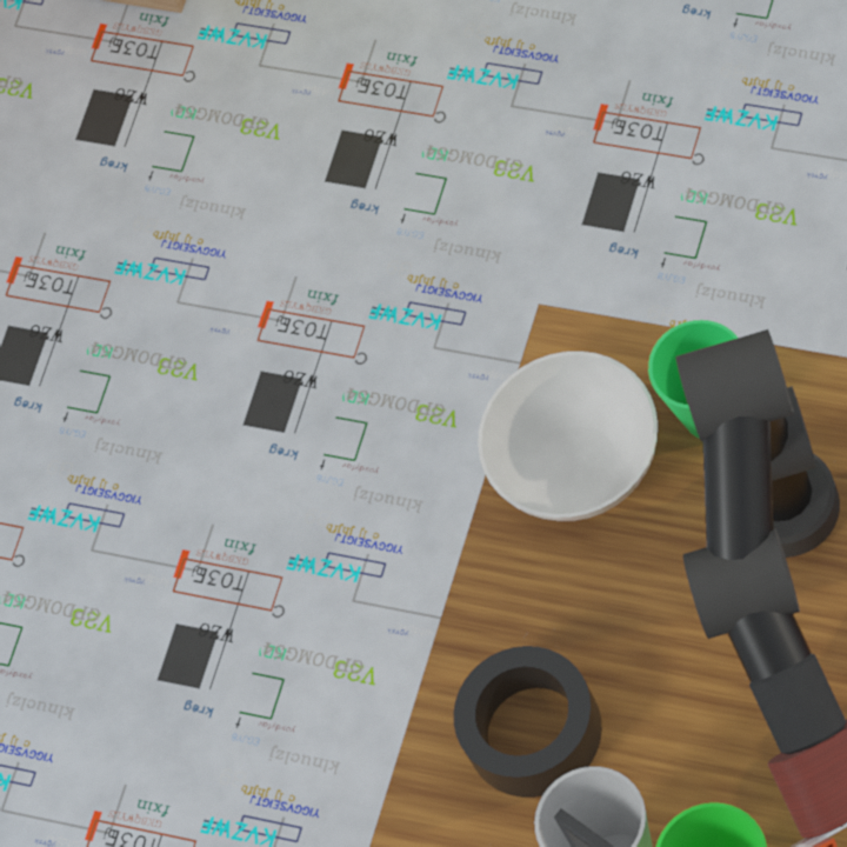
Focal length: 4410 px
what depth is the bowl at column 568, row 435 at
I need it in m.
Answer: 3.65m
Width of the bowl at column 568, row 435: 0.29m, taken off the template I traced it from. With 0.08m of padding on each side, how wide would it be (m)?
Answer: 0.45m
